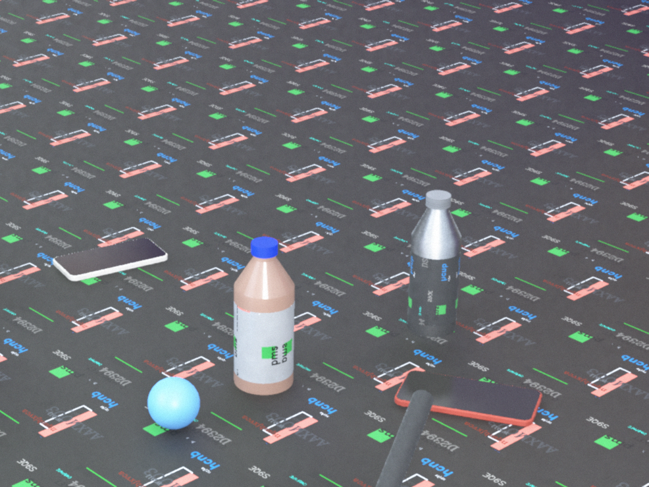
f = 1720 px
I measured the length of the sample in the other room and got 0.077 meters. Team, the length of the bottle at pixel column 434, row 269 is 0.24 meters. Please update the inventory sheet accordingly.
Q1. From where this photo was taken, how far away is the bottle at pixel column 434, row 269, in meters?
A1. 2.71 meters.

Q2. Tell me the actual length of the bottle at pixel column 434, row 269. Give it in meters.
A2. 0.24 meters.

